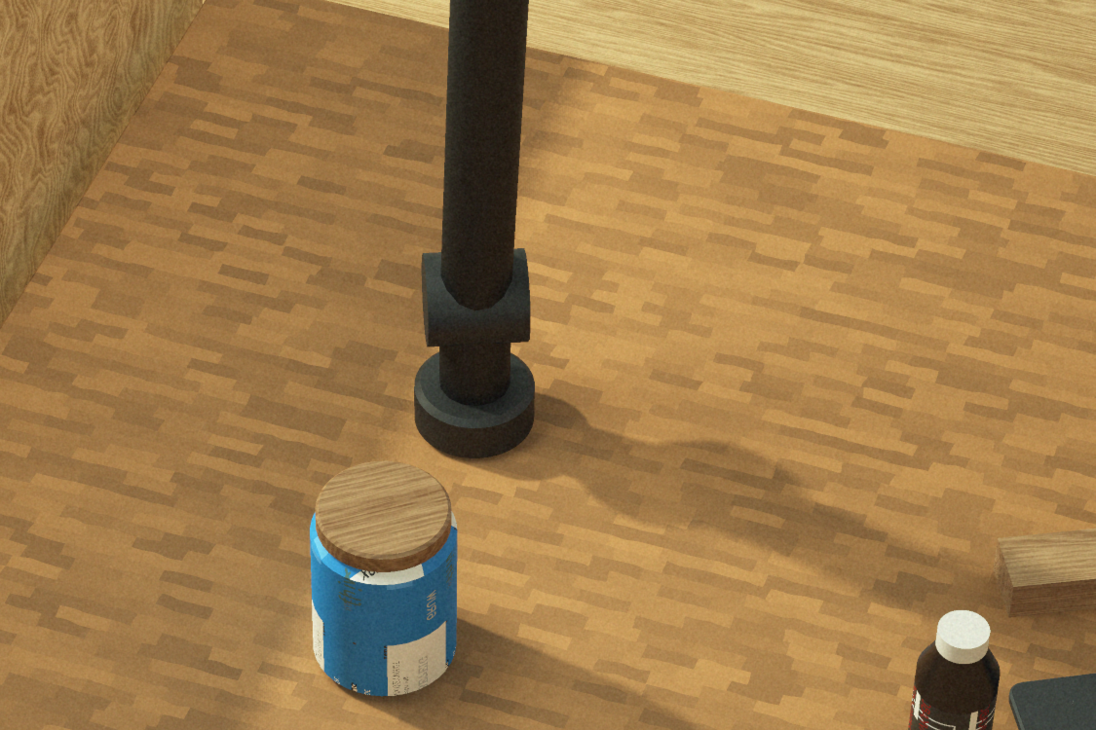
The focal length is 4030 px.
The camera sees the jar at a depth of 2.3m.
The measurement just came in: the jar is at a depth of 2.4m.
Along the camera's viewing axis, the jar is 2.4m out.
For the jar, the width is 0.1m.
